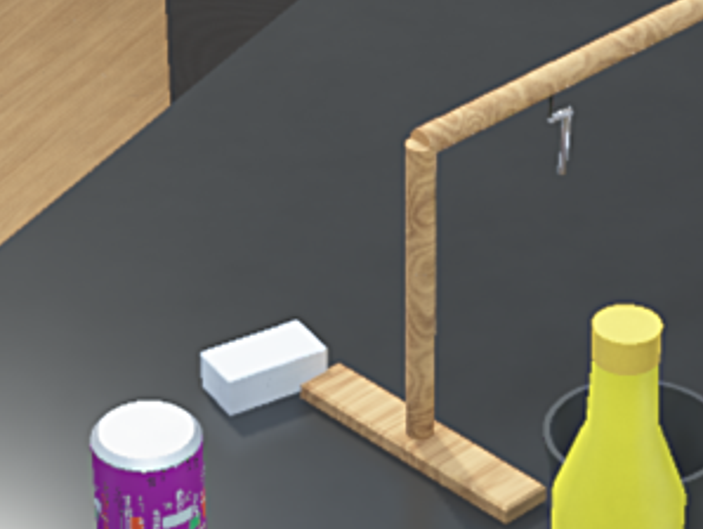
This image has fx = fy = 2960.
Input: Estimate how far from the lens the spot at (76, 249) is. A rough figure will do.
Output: approximately 1.8 m
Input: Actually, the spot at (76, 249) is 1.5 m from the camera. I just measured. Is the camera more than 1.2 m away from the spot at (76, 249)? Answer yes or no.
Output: yes
